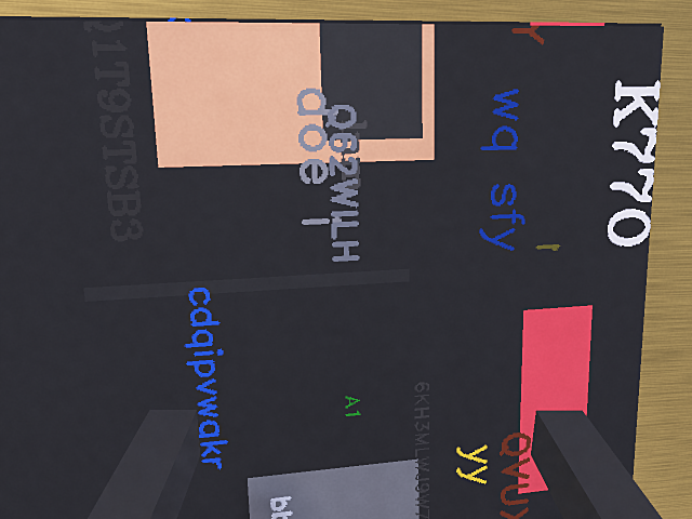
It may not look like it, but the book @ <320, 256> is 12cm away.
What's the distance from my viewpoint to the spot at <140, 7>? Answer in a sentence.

Relative to the camera, the spot at <140, 7> sits at a depth of 13.3cm.

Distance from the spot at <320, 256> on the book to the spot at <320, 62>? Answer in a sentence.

Going straight from the spot at <320, 256> on the book to the spot at <320, 62> covers 3.9cm.

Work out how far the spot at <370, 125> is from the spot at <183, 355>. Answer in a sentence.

The segment joining the spot at <370, 125> and the spot at <183, 355> has a length of 6.1cm.

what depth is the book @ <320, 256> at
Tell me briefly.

The camera sees the book @ <320, 256> at a depth of 12cm.

